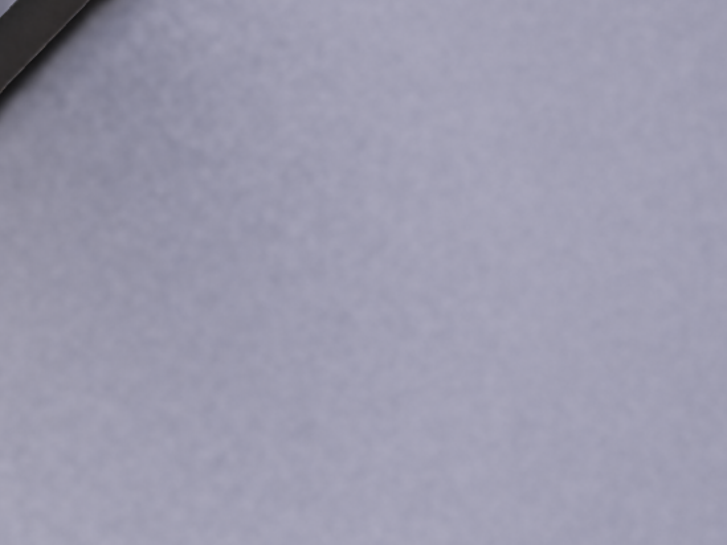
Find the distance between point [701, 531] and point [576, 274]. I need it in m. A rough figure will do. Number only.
0.04
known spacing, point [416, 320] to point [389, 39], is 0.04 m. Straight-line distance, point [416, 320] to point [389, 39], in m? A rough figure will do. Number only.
0.04
